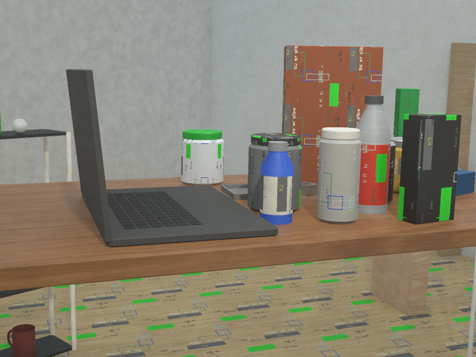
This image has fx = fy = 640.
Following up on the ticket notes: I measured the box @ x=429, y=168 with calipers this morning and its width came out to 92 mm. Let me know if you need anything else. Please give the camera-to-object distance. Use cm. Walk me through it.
Actual size: about 9.2 cm (your figure)
Edge pixels: (401, 167), (457, 170)
Size in the image = sqrt((457 - 401)^2 + (170 - 167)^2) = 56 px
Distance = focal length * actual size / size in the image = 640 * 9.2 / 56 = 105.1 cm
